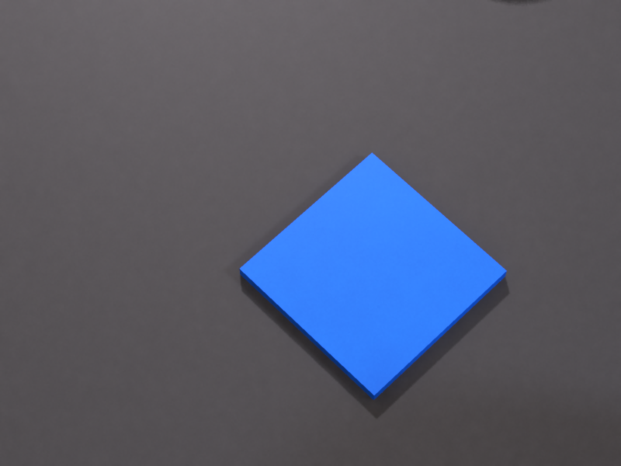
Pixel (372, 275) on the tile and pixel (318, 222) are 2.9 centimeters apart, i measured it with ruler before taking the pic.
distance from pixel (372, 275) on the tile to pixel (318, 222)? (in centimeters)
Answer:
2.9 centimeters.
